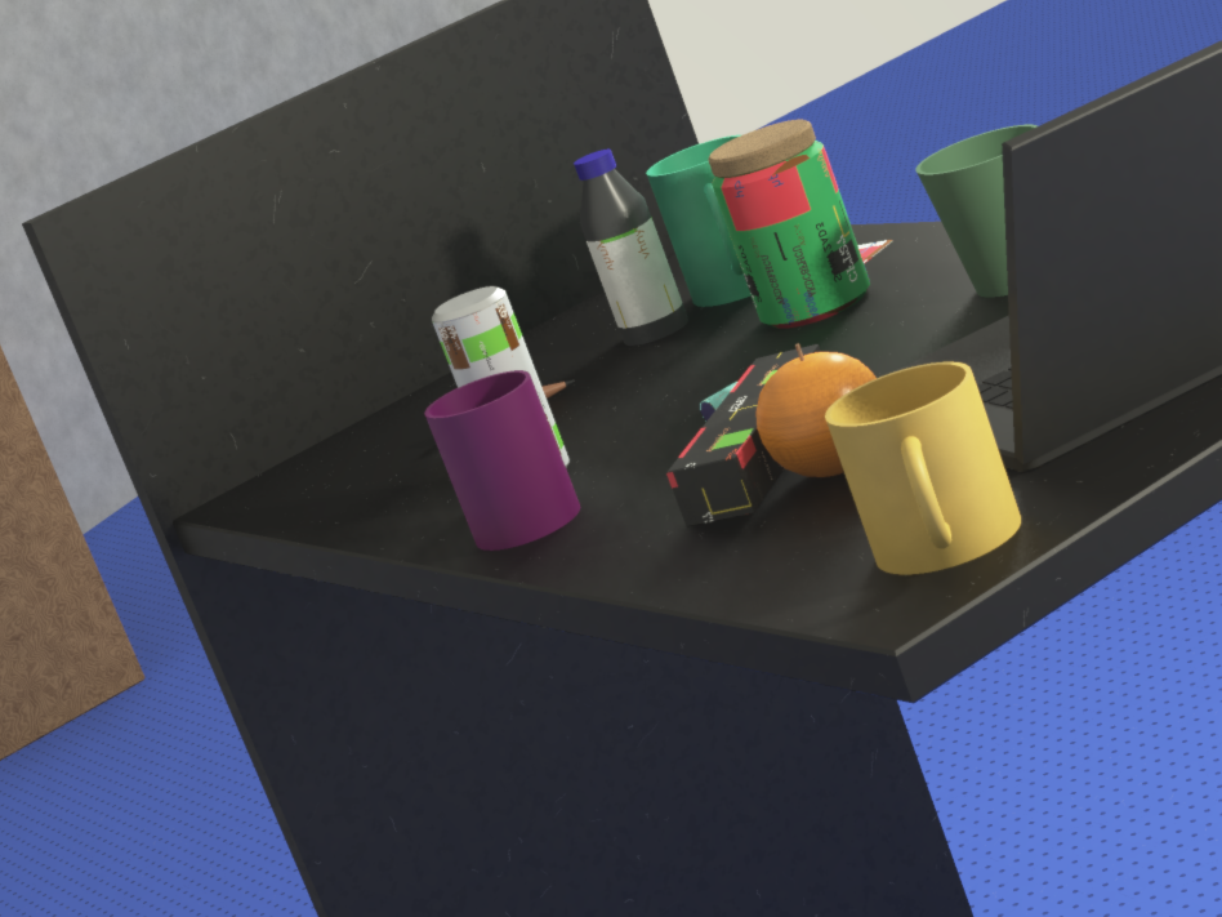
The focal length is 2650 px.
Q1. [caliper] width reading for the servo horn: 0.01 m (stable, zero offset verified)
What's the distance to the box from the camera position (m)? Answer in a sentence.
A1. The camera is 1.58 m from the box.

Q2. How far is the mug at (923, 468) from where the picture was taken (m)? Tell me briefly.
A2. Somewhere near 1.34 m.

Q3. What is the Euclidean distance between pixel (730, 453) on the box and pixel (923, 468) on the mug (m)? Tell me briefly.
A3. Approximately 0.25 m.

